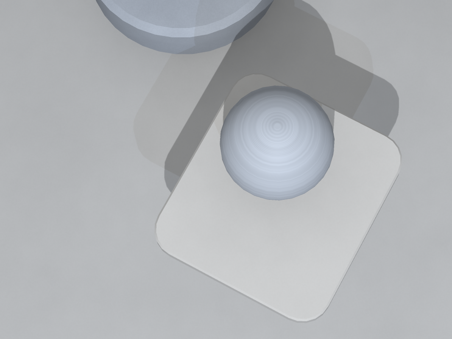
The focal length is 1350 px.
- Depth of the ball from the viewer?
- Depth: 642 mm.
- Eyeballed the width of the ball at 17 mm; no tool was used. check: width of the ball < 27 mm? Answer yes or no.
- no
